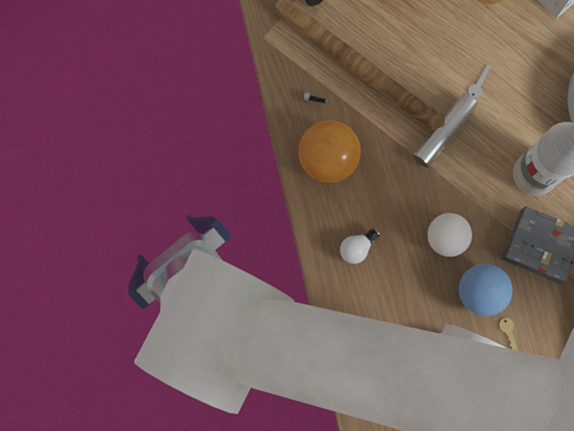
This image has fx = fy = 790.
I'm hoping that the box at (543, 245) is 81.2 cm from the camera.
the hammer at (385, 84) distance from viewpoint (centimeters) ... 106.3
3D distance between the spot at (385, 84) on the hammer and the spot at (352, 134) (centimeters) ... 9.8
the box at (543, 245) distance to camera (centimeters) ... 101.4
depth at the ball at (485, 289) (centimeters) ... 96.8
